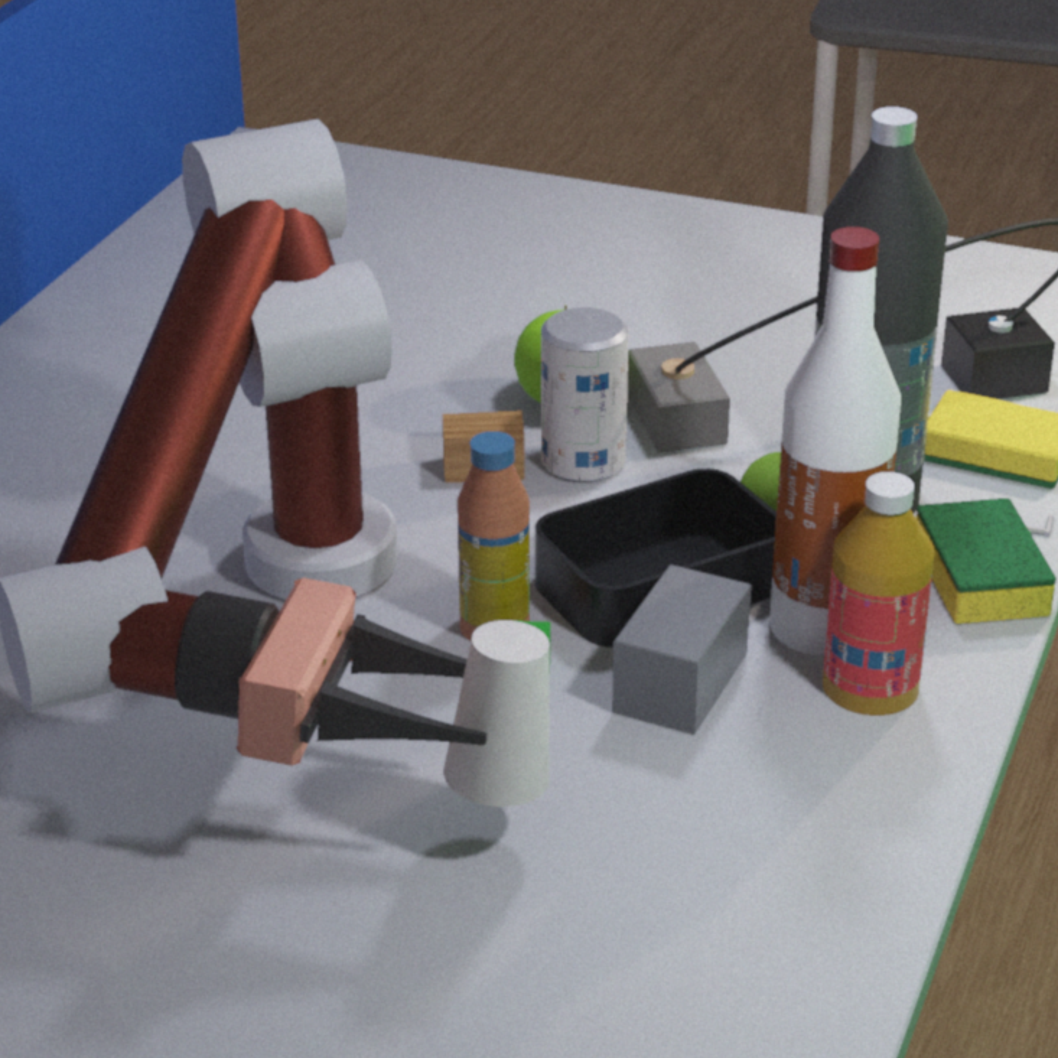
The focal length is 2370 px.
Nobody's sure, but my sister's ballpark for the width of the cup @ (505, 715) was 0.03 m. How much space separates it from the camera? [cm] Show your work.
Real size: about 5.5 cm
Opposite edges: (456, 713), (549, 713)
Size in the image = 549 - 456 = 93 px
Distance = focal length * real size / size in the image = 2370 * 5.5 / 93 = 140.2 cm
